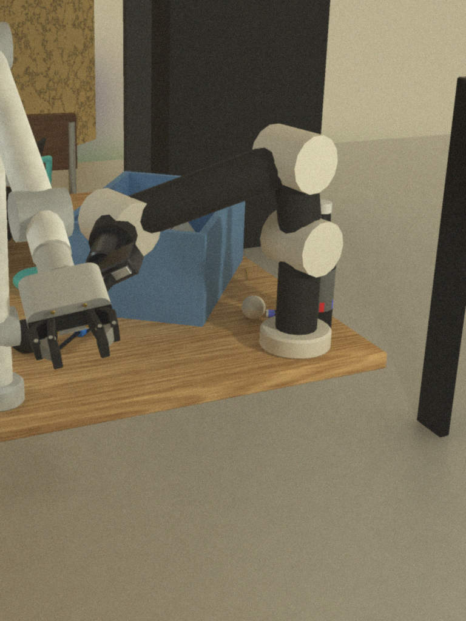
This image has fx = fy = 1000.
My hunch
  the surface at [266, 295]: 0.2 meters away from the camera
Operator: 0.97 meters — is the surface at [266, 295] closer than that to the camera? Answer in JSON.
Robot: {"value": false}
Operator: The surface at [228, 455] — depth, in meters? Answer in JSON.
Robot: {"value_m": 3.07}
